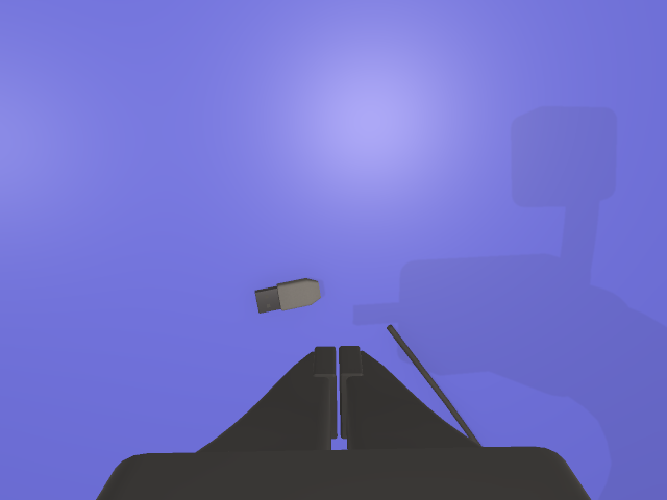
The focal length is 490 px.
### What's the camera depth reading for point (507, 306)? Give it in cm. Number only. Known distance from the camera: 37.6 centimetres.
37.6

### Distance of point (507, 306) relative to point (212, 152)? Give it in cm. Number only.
24.5

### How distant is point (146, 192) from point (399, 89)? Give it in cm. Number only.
17.8

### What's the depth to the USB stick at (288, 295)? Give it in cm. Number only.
32.9

